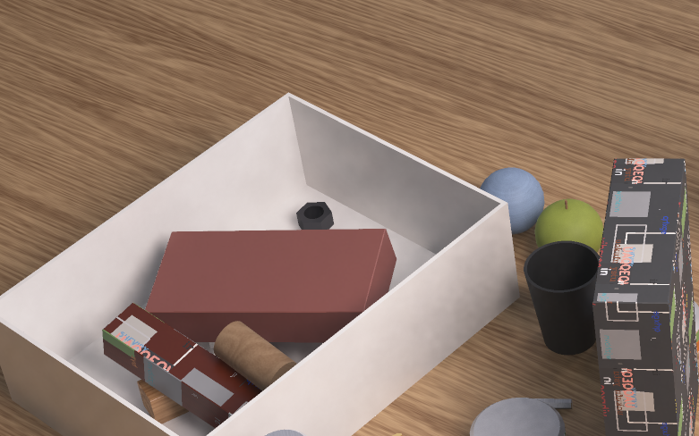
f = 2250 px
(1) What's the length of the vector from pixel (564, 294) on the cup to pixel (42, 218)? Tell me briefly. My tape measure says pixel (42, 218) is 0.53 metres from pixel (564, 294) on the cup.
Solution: The answer is 0.53 metres.
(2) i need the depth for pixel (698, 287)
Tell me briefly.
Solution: Depth: 1.83 metres.
